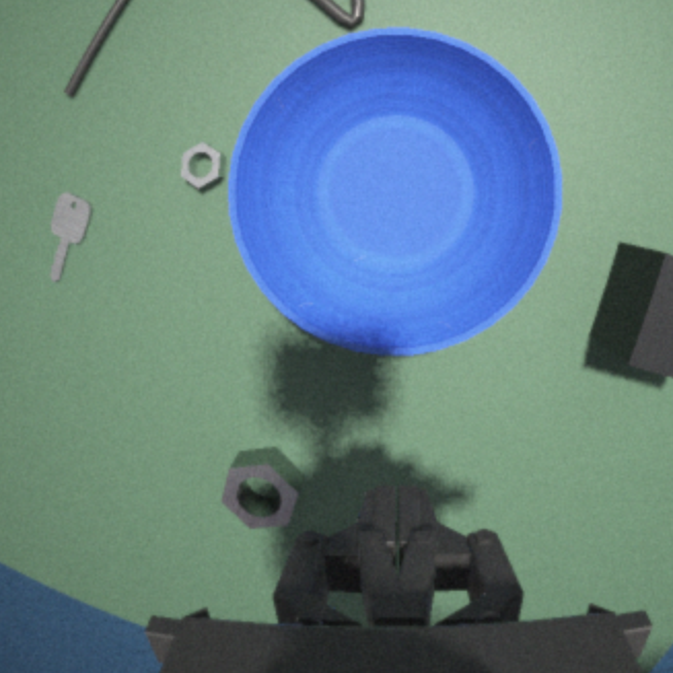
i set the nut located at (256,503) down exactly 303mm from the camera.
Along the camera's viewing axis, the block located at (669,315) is 202mm out.
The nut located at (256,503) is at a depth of 303mm.
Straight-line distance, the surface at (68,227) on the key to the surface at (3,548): 287mm.
